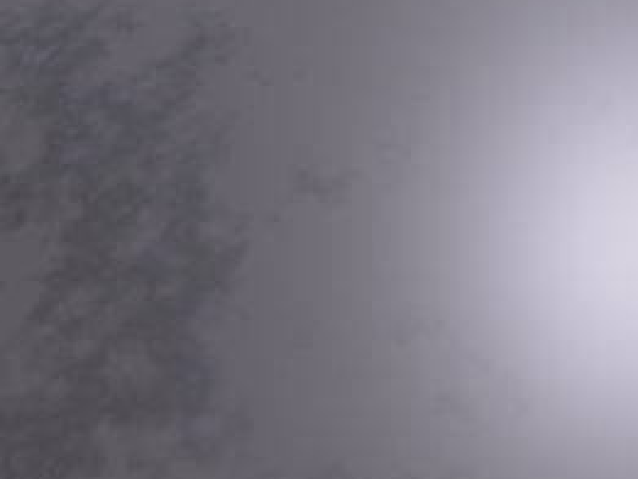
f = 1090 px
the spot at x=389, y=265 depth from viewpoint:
0.23 meters
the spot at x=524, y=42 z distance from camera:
0.26 meters
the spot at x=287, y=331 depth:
0.22 meters
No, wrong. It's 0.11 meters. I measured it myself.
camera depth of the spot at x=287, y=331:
0.11 meters
